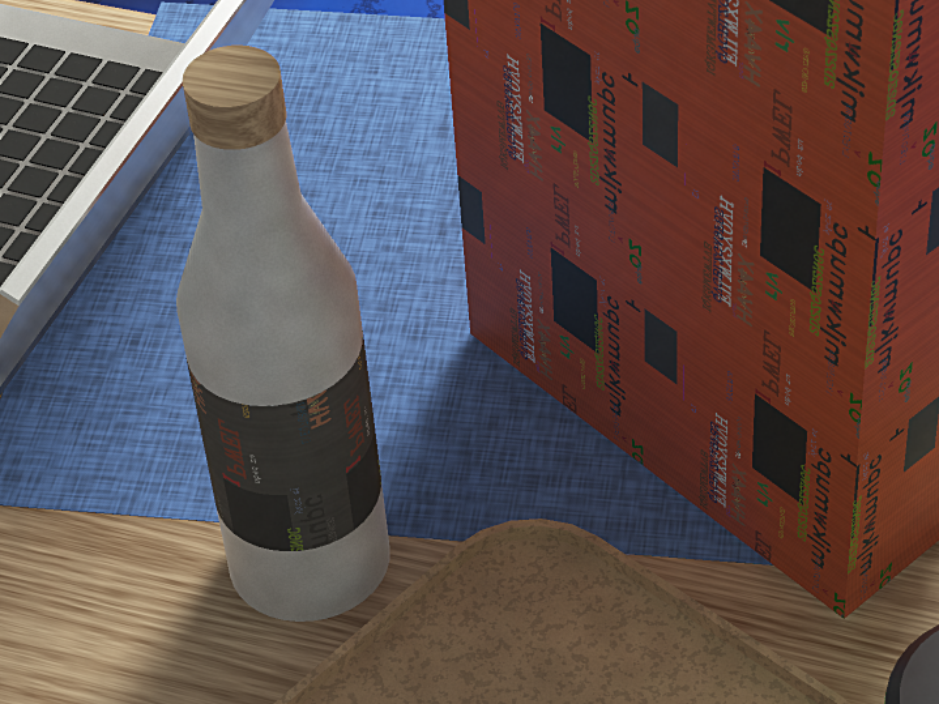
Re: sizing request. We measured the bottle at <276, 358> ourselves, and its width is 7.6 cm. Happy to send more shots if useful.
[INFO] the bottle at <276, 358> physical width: 7.6 cm
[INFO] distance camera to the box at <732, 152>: 100.8 cm
